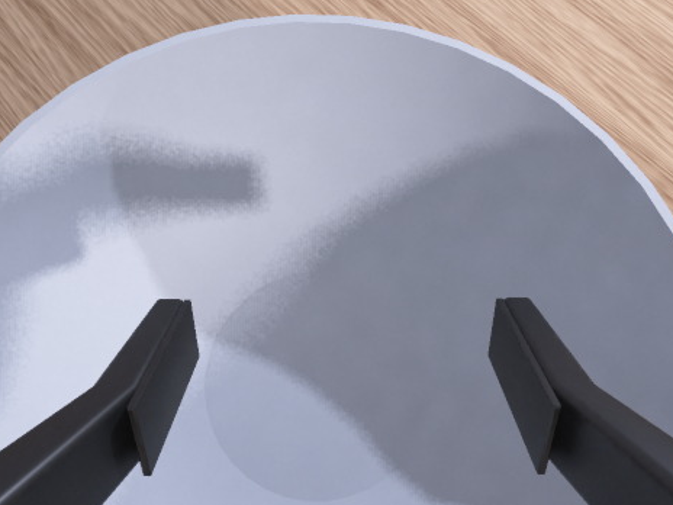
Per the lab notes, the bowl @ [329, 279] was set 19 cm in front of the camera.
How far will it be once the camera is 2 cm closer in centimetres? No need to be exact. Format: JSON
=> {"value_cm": 17}
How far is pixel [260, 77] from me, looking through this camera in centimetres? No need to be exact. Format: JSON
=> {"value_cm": 16}
